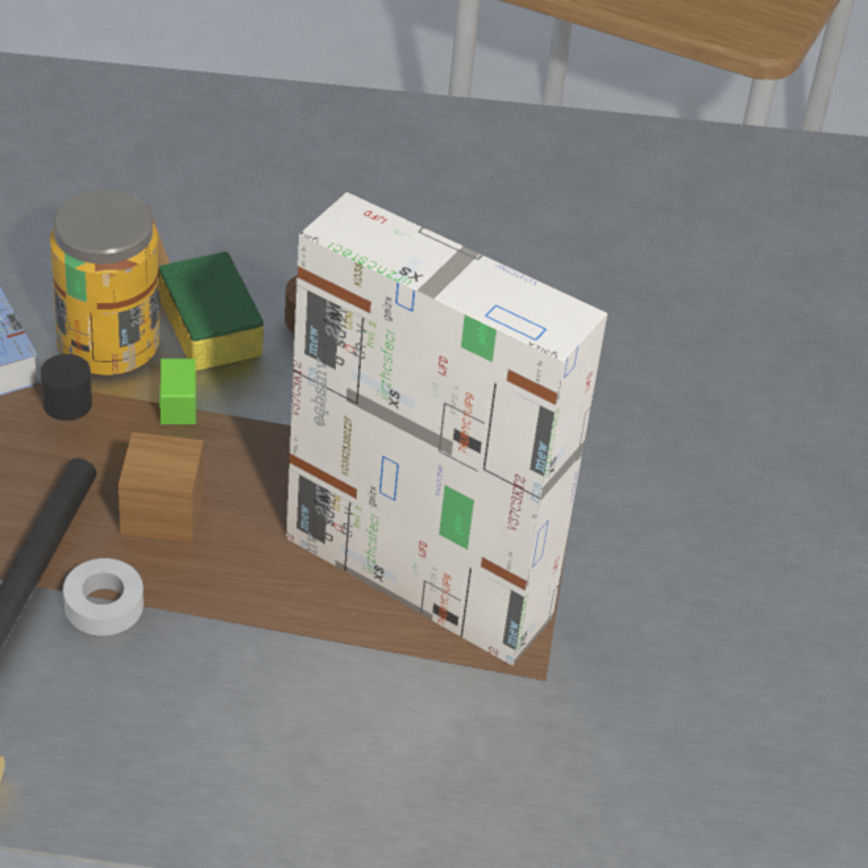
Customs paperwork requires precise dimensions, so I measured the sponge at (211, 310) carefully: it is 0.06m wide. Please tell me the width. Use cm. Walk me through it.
Physical size = 6.0 cm (from the question)
There's nothing to calculate: the width is 6.0 cm.
